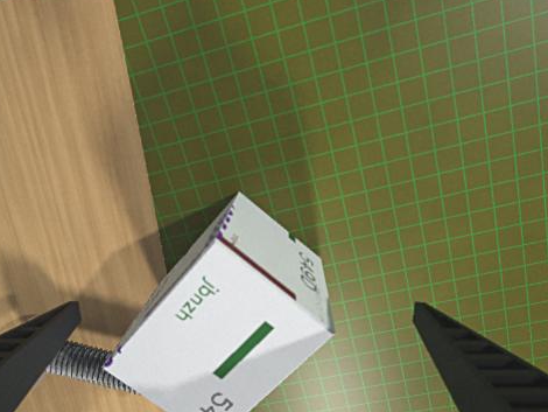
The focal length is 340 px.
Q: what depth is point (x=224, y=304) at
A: approx. 0.112 m
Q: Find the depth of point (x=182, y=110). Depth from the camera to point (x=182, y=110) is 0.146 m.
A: 0.146 m
